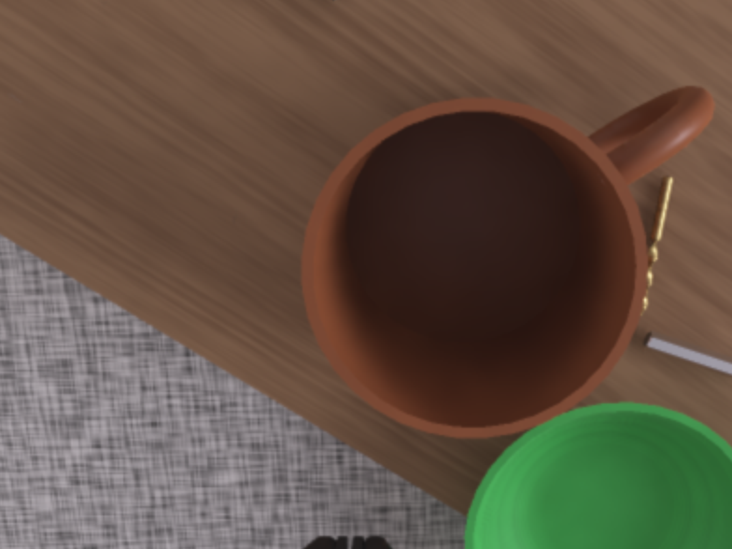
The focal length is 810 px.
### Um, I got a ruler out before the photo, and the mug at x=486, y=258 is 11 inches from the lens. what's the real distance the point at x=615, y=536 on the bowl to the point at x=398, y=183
6.1 inches

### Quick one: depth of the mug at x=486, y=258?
11 inches

